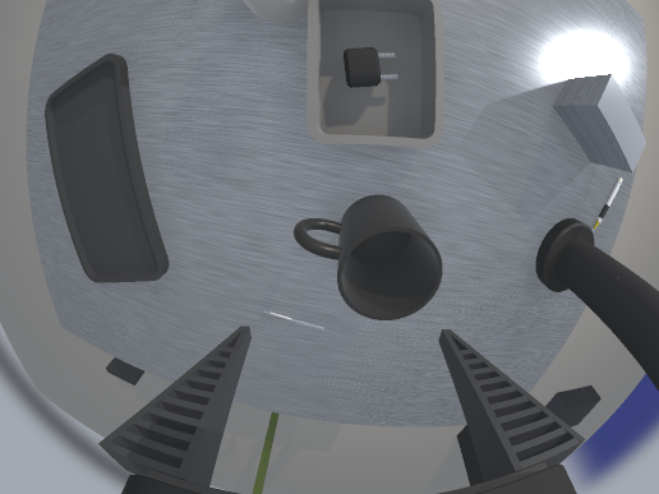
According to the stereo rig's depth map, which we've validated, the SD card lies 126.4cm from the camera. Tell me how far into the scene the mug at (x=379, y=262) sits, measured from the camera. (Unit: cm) 27.4cm
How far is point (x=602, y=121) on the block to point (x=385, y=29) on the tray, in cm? 21.6cm
